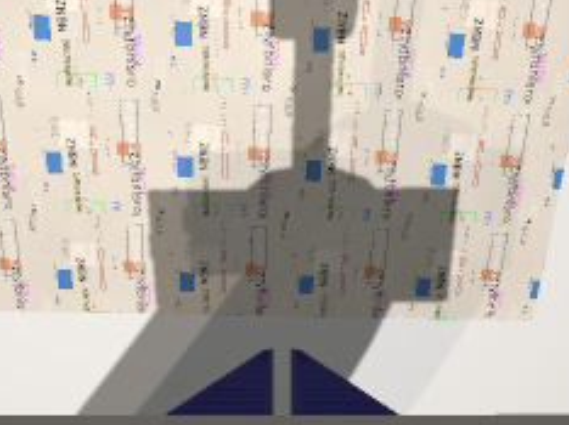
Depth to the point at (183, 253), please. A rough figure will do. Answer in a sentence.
The camera is 0.25 m from the point at (183, 253).
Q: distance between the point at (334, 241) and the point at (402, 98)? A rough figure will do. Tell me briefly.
Around 0.08 m.
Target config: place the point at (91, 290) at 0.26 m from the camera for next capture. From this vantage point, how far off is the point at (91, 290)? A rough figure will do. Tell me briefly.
Looks like 0.25 m.
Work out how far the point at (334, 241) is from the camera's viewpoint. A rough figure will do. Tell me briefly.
Somewhere near 0.25 m.
